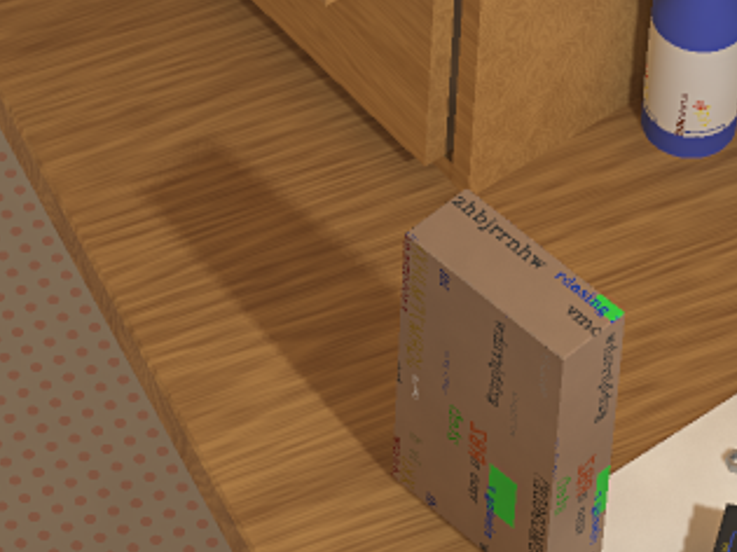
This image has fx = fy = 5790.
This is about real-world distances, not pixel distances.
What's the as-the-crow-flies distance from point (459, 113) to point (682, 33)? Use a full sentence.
Going straight from point (459, 113) to point (682, 33) covers 0.11 meters.

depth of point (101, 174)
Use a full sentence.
Relative to the camera, point (101, 174) sits at a depth of 2.62 meters.

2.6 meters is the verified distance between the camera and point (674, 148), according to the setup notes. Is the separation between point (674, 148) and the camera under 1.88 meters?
no

